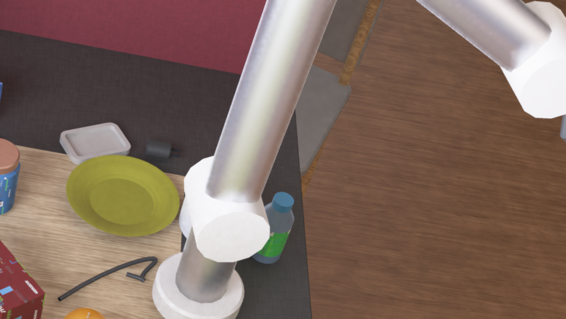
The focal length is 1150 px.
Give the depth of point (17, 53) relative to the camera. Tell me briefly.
It's roughly 192 cm from the lens.
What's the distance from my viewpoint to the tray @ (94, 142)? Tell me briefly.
Somewhere near 181 cm.
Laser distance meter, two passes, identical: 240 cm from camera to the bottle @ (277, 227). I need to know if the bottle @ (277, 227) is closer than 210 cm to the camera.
No
